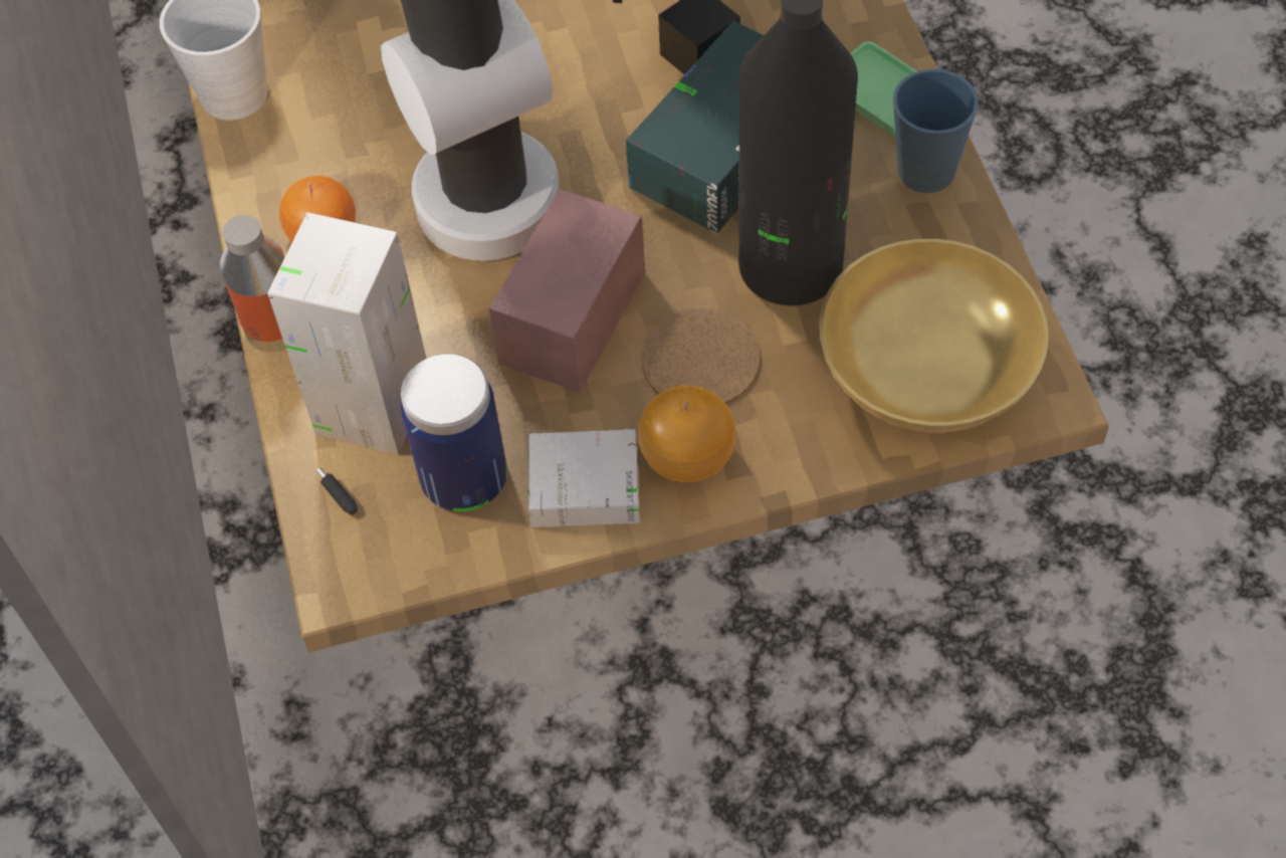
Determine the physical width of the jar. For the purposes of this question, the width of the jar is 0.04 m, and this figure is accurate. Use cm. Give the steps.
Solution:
True span = 4.0 cm (from the question)
Answer: 4.0 cm
